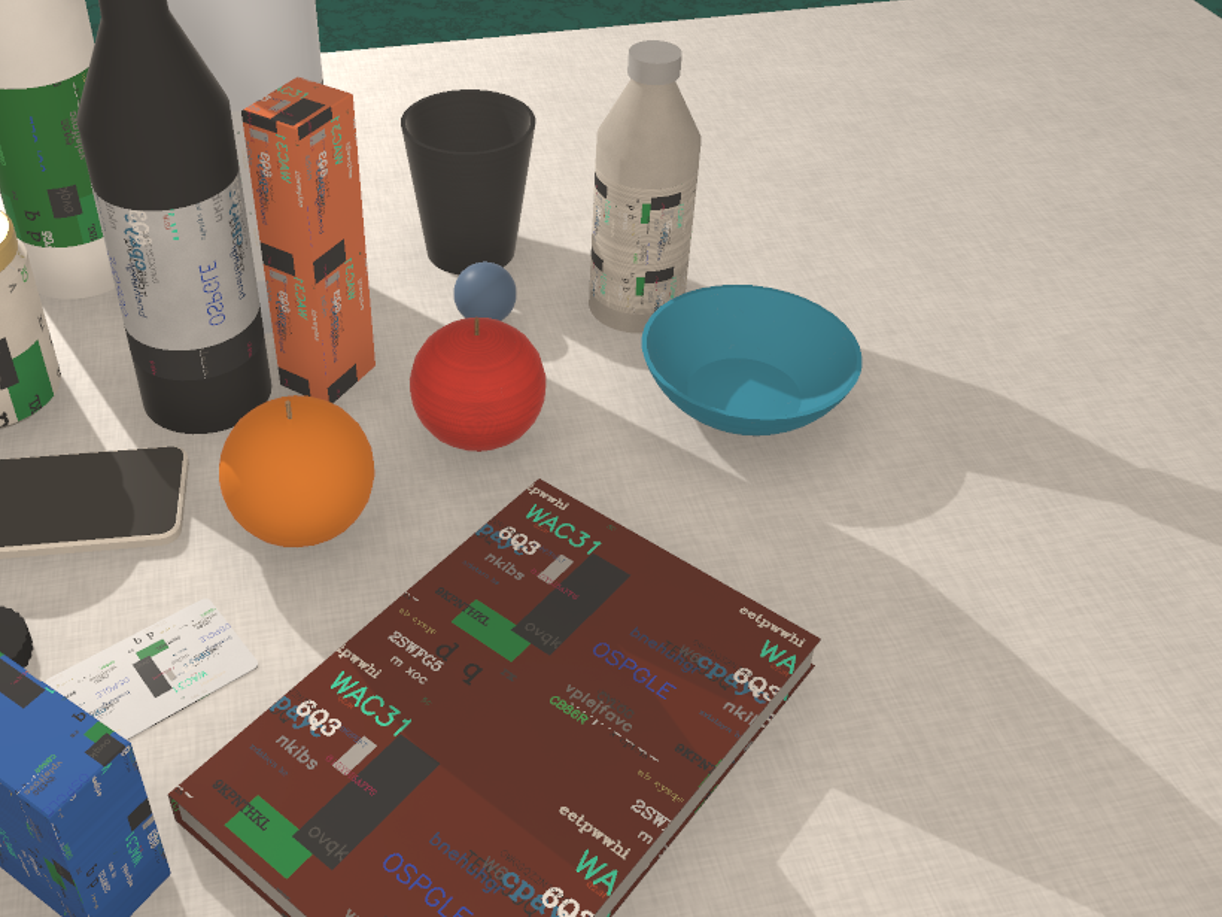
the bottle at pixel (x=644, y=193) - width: 5.9 cm
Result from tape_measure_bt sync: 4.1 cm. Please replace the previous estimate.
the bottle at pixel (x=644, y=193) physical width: 4.1 cm
